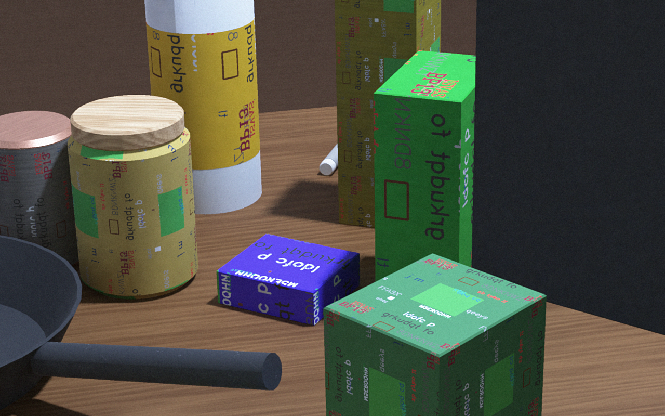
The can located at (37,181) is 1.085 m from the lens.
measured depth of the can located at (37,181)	1.085 m.
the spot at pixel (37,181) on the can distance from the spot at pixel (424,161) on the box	0.296 m.
